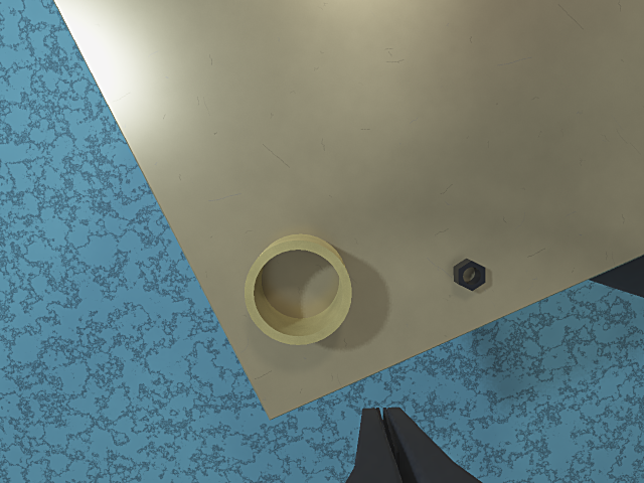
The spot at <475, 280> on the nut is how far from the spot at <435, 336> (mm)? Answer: 69
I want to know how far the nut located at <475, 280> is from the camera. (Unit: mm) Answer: 376
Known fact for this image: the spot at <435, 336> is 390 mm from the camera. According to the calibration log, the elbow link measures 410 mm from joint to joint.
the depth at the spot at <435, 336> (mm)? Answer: 390
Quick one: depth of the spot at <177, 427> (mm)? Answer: 1388
